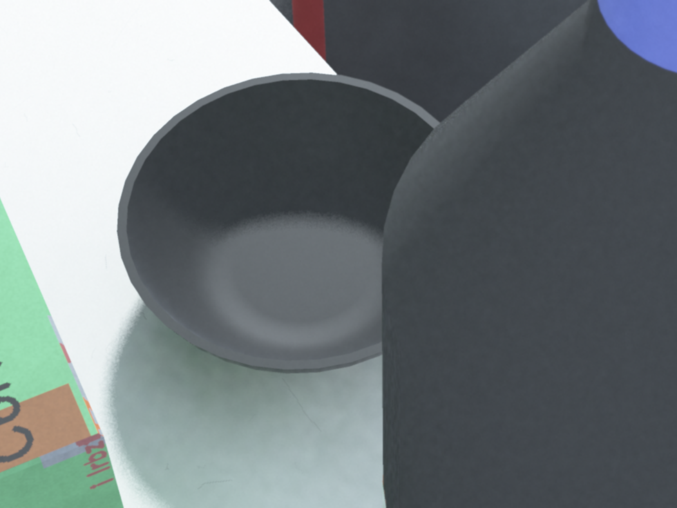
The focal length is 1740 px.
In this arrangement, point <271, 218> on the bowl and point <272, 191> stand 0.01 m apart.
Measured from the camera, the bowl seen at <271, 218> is 0.534 m away.
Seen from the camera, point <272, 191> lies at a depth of 0.539 m.
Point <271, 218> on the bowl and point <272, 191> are 0.01 m apart.
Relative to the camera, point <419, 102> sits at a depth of 1.506 m.
